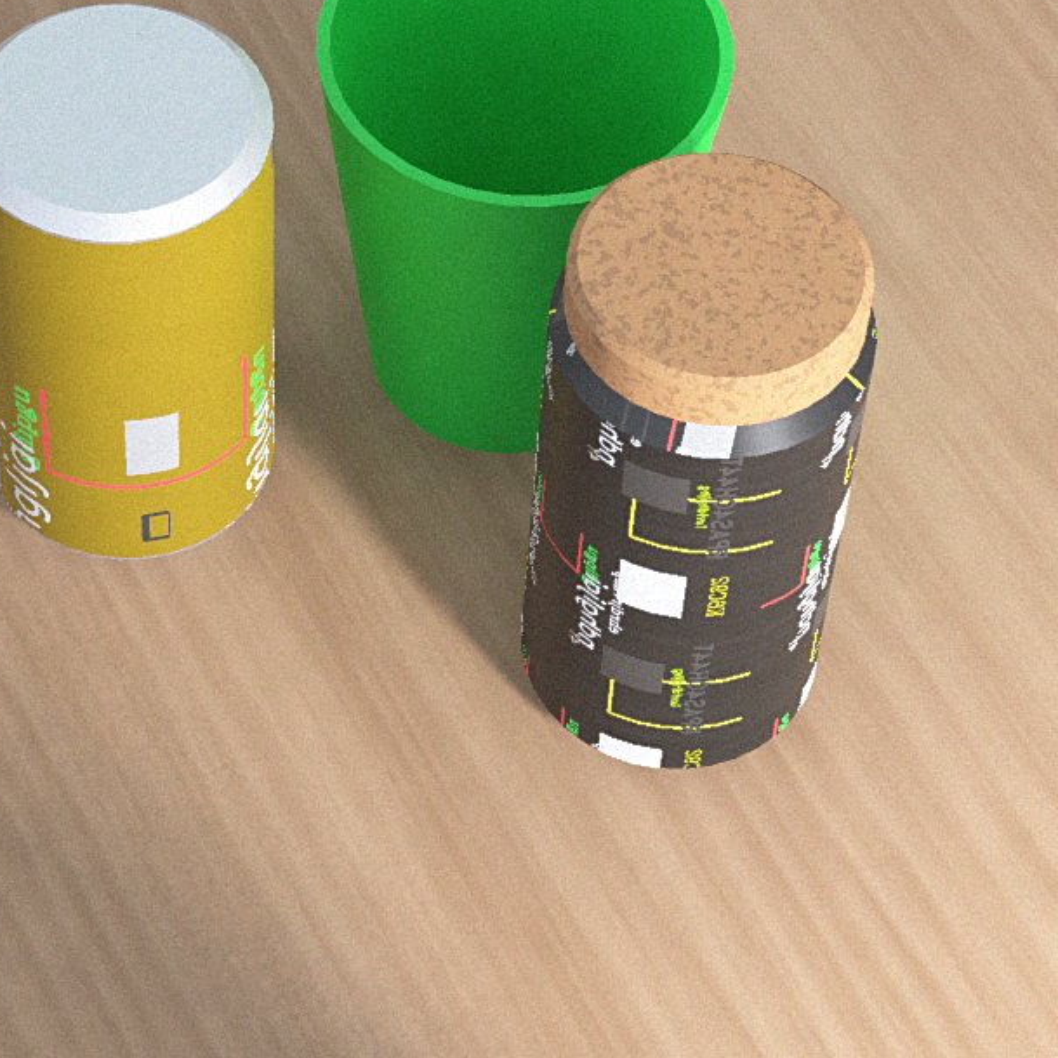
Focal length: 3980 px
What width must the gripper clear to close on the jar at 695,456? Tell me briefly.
Probably around 6.4 centimeters.
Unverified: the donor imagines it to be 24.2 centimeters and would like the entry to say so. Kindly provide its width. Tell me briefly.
6.4 centimeters or so.
